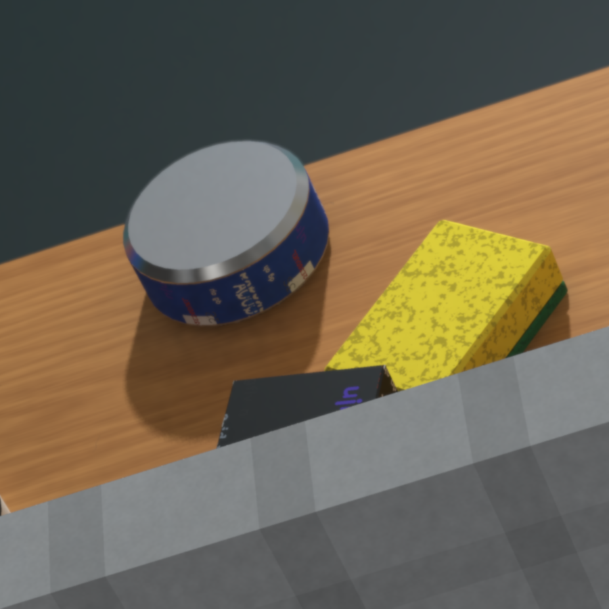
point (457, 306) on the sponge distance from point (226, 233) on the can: 0.12 meters
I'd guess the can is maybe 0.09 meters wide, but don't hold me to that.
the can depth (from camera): 1.31 meters
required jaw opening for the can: 0.08 meters
